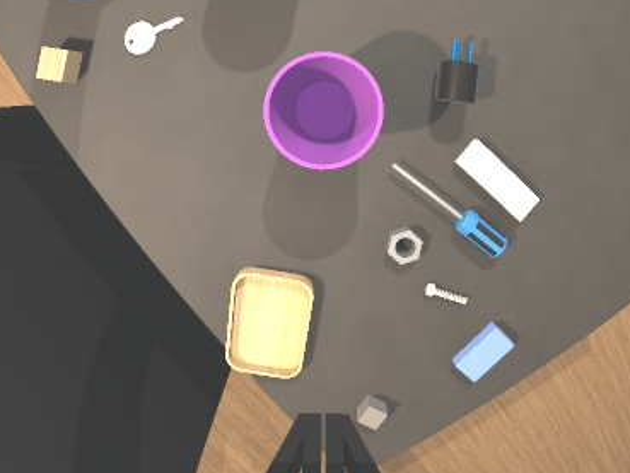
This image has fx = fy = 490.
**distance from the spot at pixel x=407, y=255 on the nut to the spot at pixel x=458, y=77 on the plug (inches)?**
5.8 inches

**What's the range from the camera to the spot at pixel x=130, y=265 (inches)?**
38.2 inches

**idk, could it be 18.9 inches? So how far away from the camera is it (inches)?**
38.2 inches

